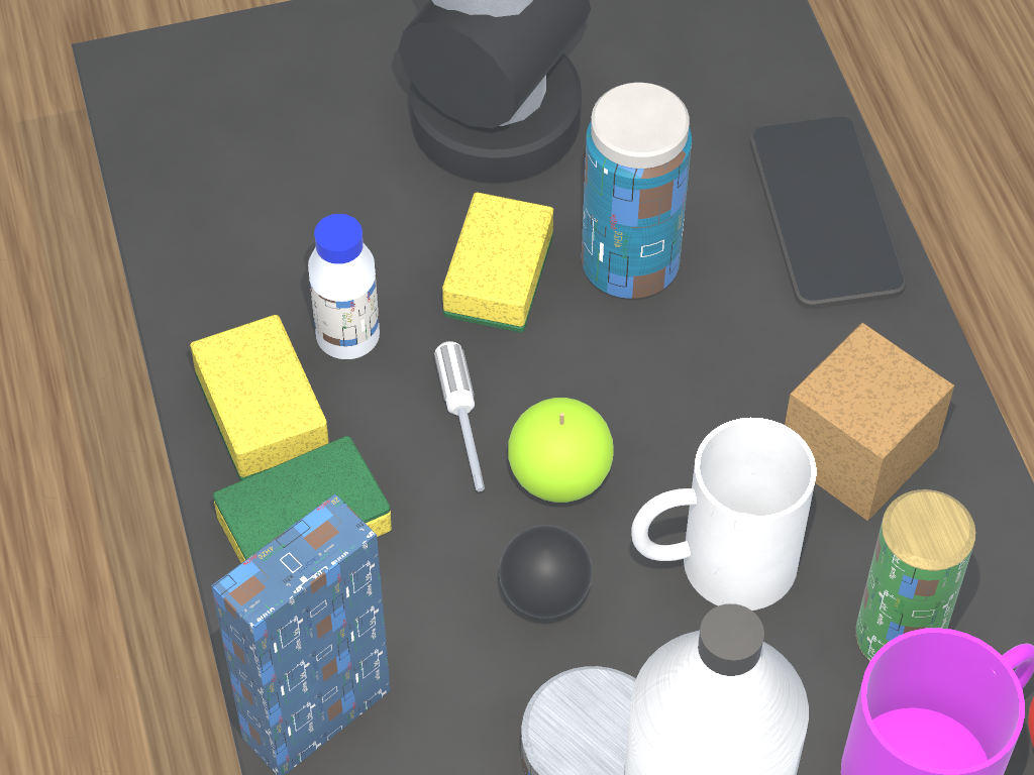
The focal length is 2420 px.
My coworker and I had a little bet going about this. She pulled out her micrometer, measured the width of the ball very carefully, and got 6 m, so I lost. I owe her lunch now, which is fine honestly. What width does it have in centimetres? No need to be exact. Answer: That 6 m doesn't fit this picture. I'd estimate 6 cm.
